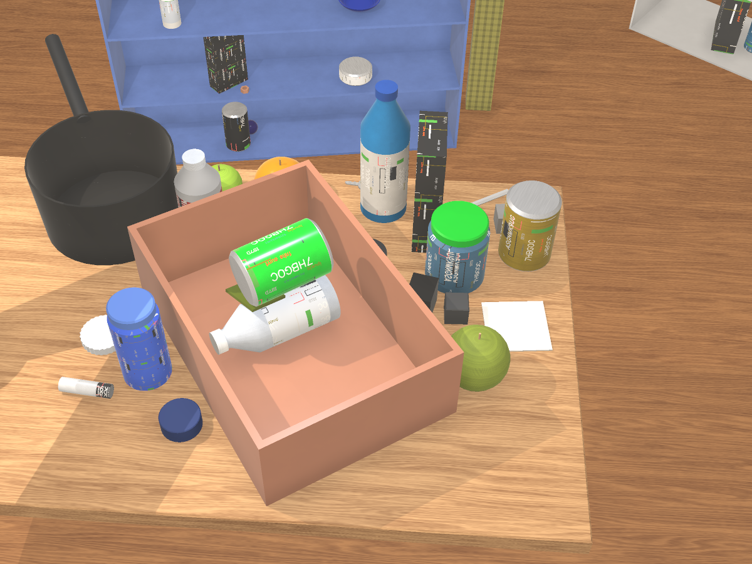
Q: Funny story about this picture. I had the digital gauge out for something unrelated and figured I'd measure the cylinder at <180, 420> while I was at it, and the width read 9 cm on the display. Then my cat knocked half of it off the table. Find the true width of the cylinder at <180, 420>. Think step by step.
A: Real size = 9.0 cm (given)
There's nothing to calculate: the width is 9.0 cm.
